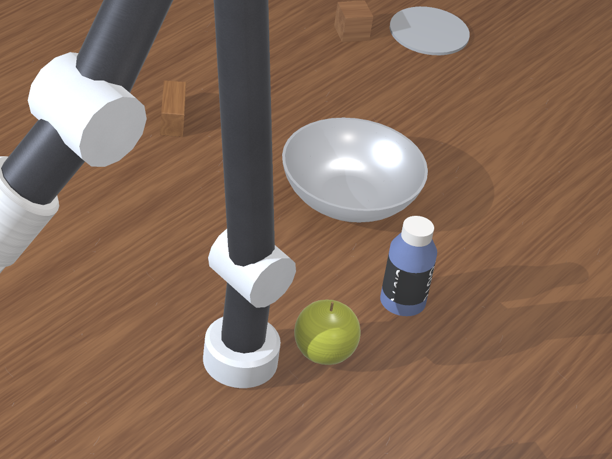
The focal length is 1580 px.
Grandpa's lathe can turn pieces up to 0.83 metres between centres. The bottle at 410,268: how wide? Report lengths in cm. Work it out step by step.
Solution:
Depth ≈ 153.0 cm
Endpoints: (387, 260), (433, 270)
Size in pixels = √((433 - 387)² + (270 - 260)²) = 47 px
True size = depth × size in pixels / focal length = 153.0 × 47 / 1580 = 4.6 cm
